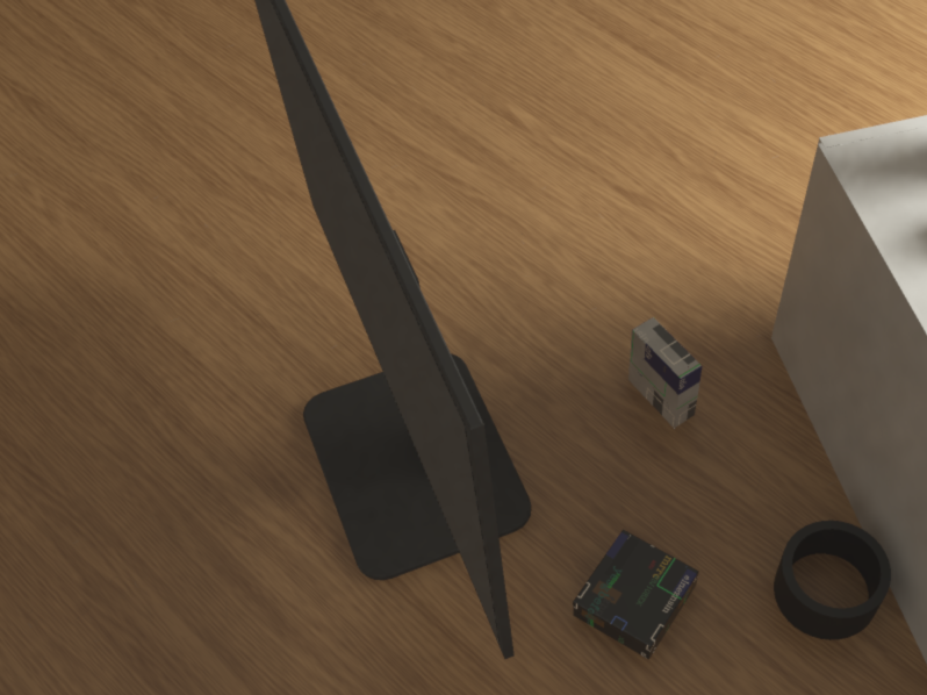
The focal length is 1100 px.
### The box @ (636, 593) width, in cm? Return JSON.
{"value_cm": 8}

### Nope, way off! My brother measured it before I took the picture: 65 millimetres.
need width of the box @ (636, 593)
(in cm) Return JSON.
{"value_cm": 6.5}

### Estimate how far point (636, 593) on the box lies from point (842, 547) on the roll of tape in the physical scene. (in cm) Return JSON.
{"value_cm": 15.9}

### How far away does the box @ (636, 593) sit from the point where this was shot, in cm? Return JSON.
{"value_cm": 77.9}

